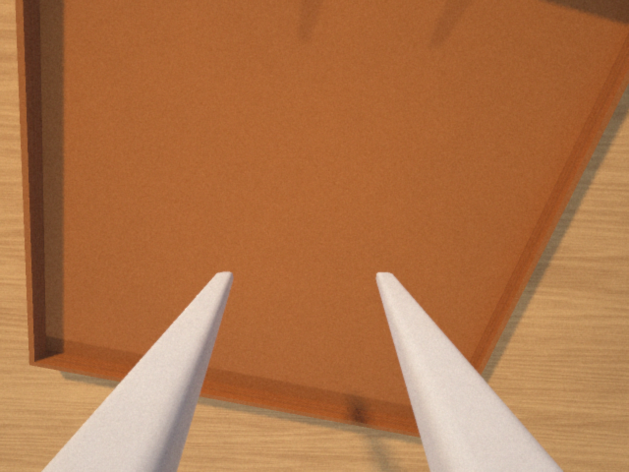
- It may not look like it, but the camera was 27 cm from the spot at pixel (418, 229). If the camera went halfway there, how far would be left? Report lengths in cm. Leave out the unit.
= 13.5
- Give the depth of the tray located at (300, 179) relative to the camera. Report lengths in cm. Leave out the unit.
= 25.7
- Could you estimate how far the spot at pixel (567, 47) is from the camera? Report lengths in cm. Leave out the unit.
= 22.7
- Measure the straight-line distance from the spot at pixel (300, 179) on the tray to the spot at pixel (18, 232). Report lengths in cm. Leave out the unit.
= 19.6
